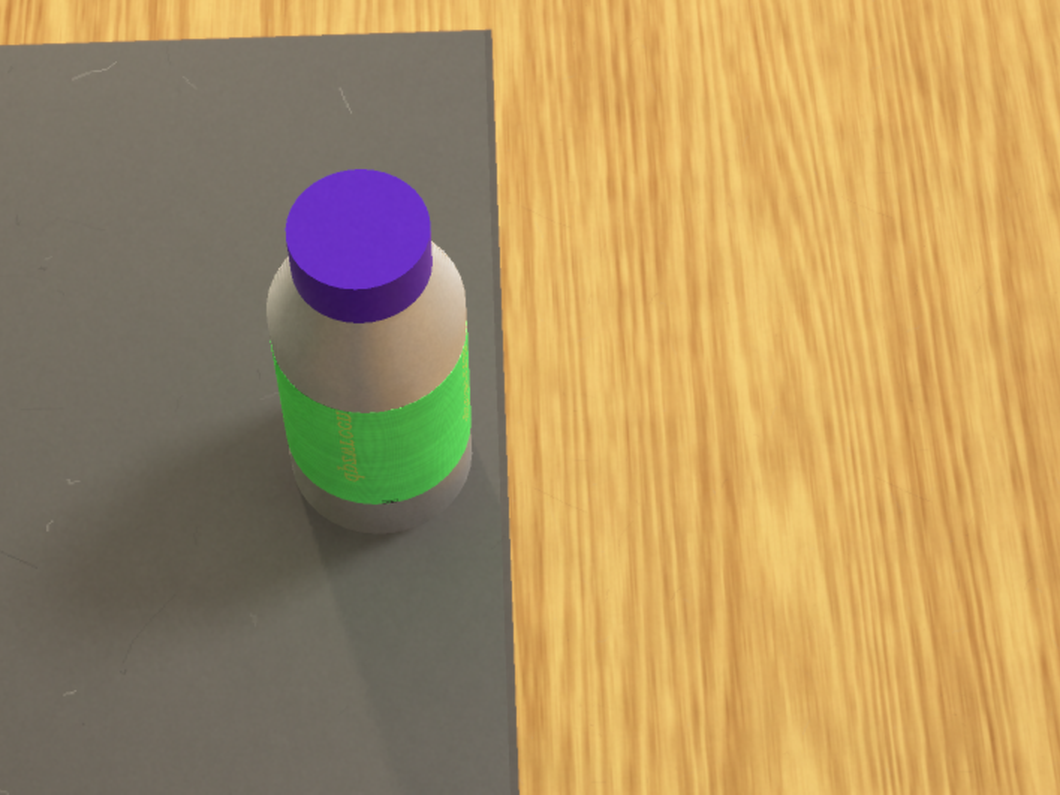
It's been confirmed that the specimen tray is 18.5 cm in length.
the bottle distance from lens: 51.3 cm.
